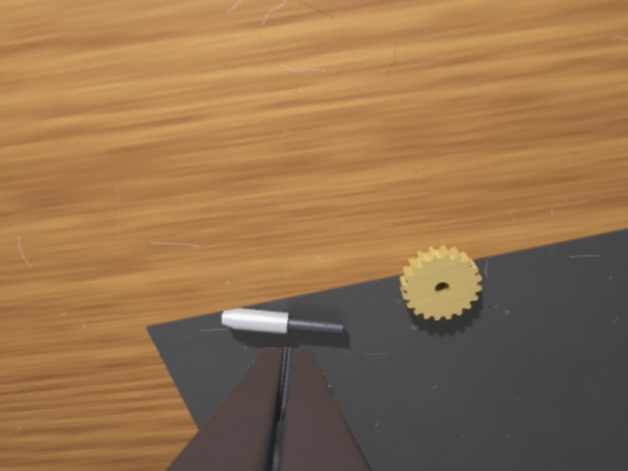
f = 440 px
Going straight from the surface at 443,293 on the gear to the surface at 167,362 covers 15.8 centimetres.
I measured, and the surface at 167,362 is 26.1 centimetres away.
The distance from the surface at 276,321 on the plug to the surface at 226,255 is 4.4 centimetres.
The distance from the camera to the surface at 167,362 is 26.1 centimetres.
